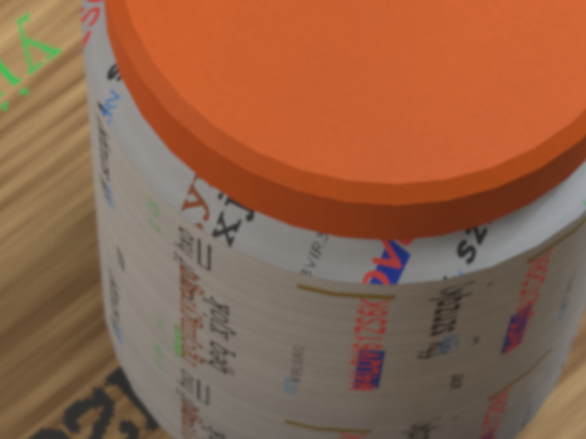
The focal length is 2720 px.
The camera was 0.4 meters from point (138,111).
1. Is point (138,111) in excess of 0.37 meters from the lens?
yes
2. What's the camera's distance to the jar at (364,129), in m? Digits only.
0.38
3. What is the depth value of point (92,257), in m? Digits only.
0.513
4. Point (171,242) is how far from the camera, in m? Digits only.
0.411
